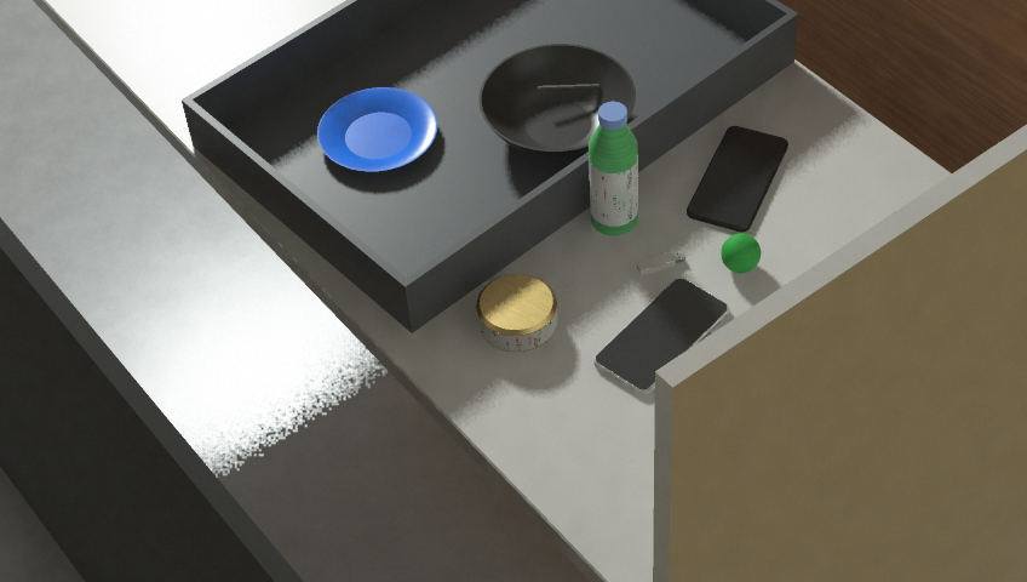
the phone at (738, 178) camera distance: 2.07 metres
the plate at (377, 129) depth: 2.15 metres
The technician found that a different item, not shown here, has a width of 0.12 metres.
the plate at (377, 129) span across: 0.14 metres
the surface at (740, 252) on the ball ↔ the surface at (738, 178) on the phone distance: 0.14 metres
